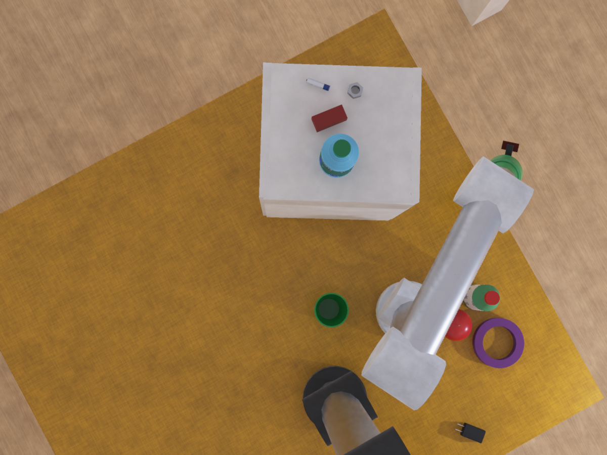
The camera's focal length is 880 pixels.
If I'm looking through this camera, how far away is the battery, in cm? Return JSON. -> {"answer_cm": 163}
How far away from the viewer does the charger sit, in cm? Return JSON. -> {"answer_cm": 198}
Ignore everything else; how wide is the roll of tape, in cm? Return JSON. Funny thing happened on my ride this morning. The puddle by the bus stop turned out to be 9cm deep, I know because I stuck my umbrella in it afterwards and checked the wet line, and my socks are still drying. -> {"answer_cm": 12}
